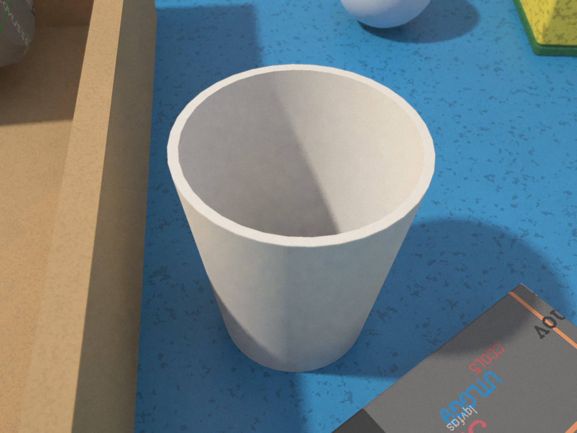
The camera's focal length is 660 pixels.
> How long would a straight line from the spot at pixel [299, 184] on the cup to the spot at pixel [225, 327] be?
6 centimeters
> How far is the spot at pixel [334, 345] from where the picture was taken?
22.2 centimeters
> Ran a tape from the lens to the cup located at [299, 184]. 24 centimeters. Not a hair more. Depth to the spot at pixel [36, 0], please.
35.5 centimeters
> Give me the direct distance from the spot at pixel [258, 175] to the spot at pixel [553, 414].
12.2 centimeters
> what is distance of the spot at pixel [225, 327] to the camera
24.4 centimeters
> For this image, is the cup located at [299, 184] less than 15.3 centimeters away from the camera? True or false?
False
